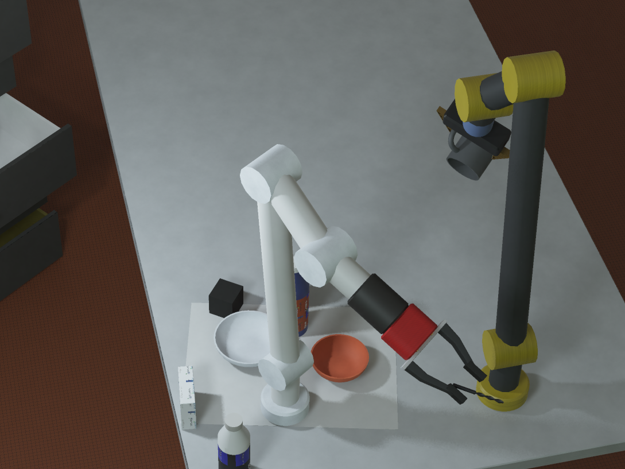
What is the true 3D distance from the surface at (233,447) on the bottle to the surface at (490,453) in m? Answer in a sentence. My estimate is 0.47 metres.
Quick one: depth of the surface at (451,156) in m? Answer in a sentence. It's about 2.81 metres away.
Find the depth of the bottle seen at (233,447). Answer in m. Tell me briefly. Estimated at 2.63 metres.
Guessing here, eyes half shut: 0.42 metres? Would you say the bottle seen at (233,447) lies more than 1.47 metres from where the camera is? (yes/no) yes
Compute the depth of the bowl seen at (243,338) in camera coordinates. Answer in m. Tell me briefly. Around 2.94 metres.
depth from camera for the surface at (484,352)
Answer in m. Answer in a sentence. I'd say 2.8 metres.
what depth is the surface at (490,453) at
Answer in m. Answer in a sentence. The surface at (490,453) sits about 2.77 metres away.
